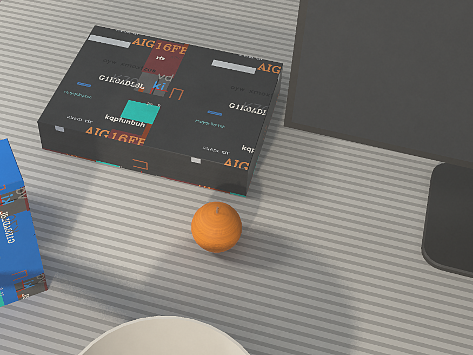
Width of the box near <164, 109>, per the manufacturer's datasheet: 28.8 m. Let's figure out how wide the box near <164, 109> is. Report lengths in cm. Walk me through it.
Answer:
28.8 m can't be right, so I'll go by the picture.
Depth ≈ 107.8 cm
Edges: (60, 82), (266, 131)
Apparent span = sqrt((266 - 60)^2 + (131 - 82)^2) = 212 px
Focal length ≈ 810 px
Actual span = depth * apparent span / focal length = 107.8 * 212 / 810 = 28.2 cm
